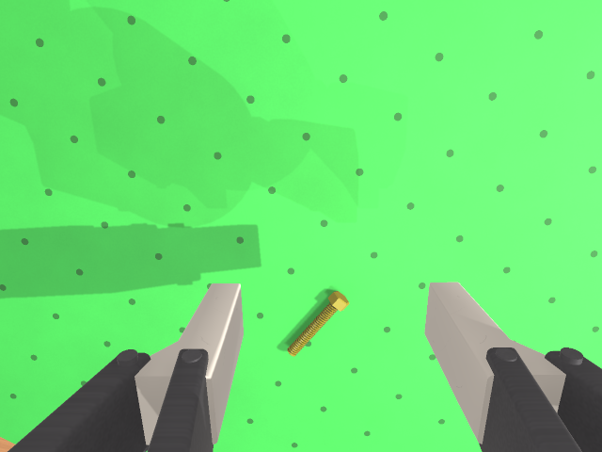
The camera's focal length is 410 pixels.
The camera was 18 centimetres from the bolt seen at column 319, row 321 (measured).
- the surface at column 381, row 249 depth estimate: 17.7 centimetres
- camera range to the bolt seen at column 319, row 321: 18 centimetres
